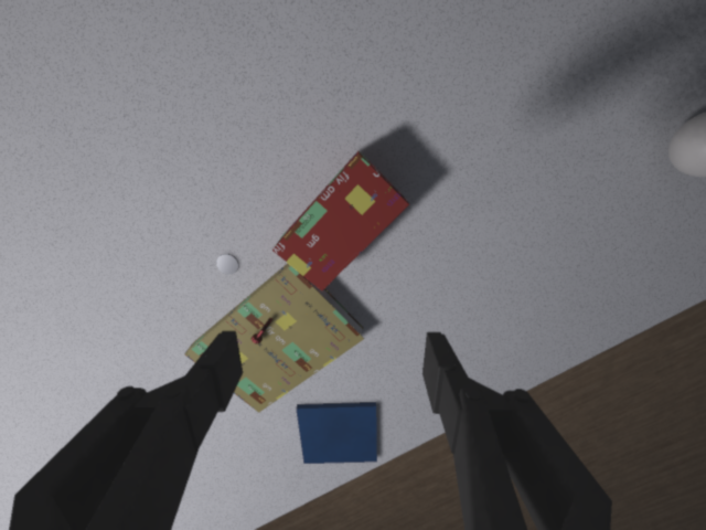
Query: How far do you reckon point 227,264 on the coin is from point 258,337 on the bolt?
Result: 87 millimeters
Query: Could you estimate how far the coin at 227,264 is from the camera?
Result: 350 millimeters
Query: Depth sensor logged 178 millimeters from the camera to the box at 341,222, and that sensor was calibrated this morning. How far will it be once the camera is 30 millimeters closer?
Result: 148 millimeters
